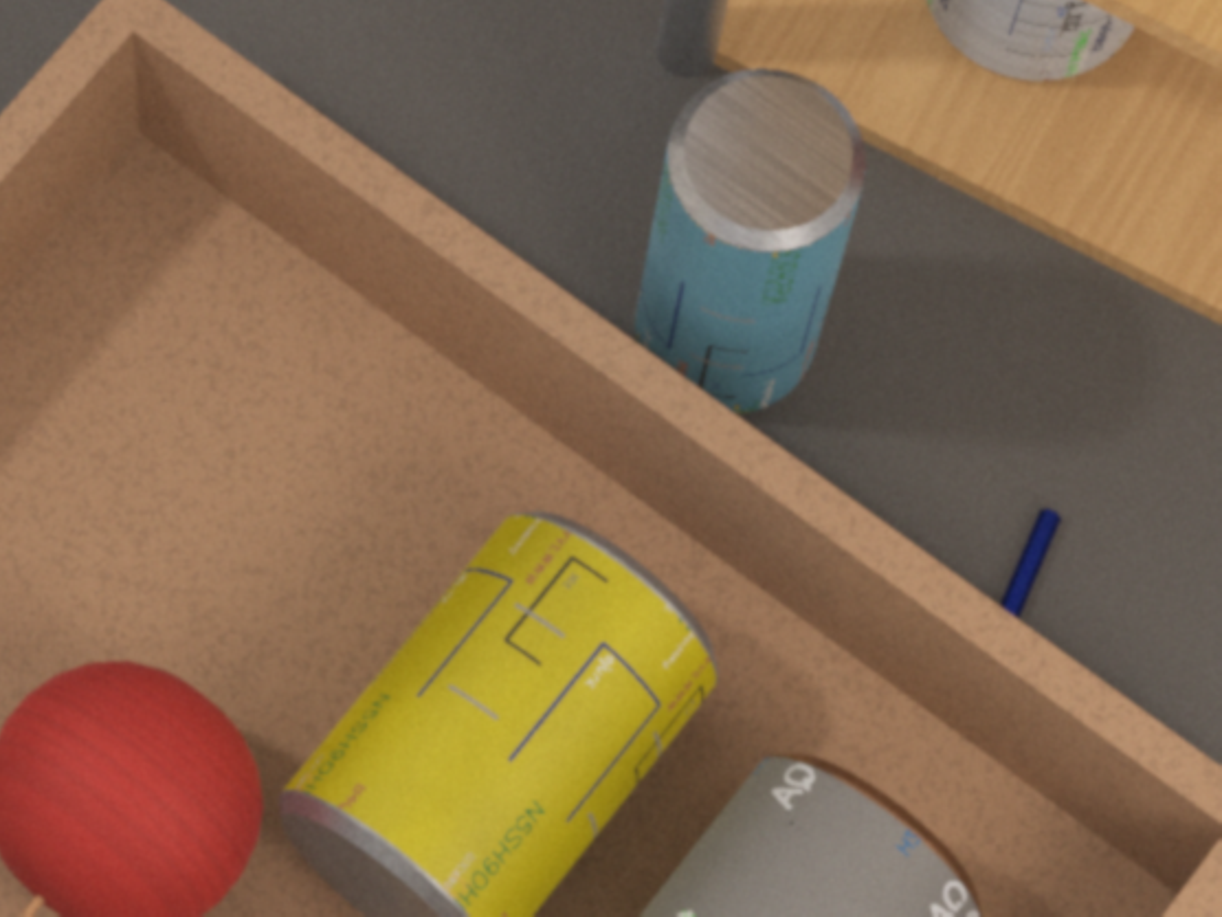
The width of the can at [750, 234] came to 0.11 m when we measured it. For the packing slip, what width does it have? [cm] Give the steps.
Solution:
Actual size = 11.0 cm (given)
No estimate is needed, so the answer is 11.0 cm.
